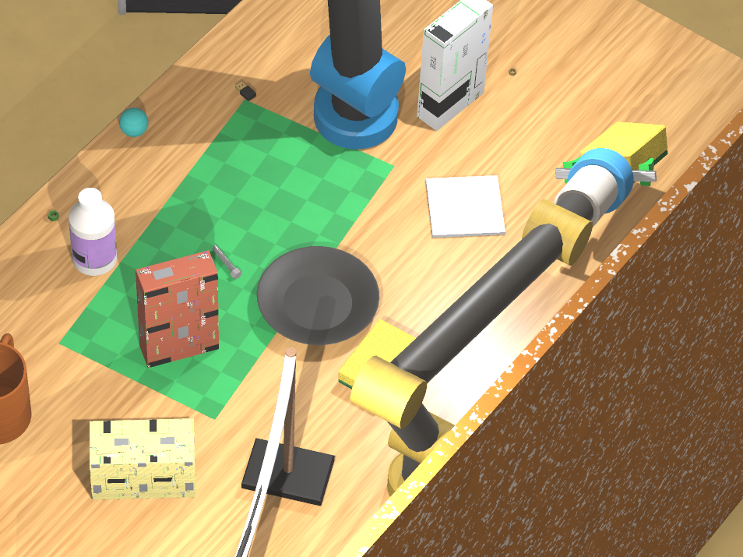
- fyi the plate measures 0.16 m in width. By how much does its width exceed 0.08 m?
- 0.08 m
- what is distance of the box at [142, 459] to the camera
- Around 3.39 m
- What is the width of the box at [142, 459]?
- Around 0.13 m
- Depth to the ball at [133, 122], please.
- Around 3.77 m
